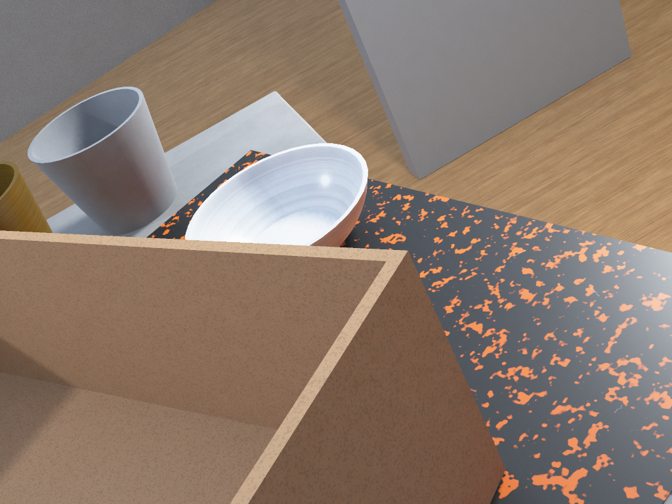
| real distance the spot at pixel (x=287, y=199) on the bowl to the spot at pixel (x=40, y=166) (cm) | 18 |
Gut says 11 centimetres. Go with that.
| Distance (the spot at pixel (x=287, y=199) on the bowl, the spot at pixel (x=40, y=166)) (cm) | 18 |
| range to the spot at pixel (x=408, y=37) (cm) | 207 |
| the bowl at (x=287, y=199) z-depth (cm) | 59 |
